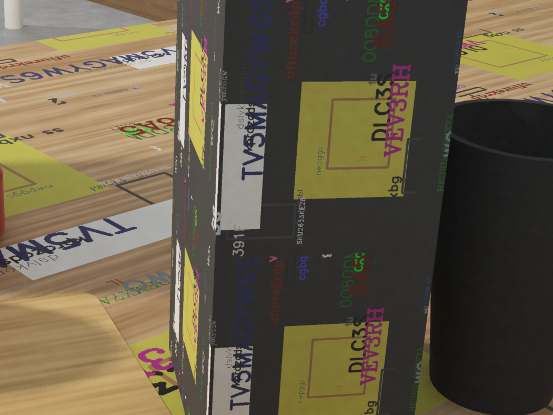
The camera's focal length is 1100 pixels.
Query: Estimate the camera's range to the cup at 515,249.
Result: 0.371 m or so.
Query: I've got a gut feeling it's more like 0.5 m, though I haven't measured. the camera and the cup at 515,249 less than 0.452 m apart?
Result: yep
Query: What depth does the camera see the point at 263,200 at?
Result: Depth: 0.311 m.
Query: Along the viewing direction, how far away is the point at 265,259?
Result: Roughly 0.319 m from the viewpoint.
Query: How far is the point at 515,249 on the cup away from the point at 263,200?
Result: Somewhere around 0.104 m.
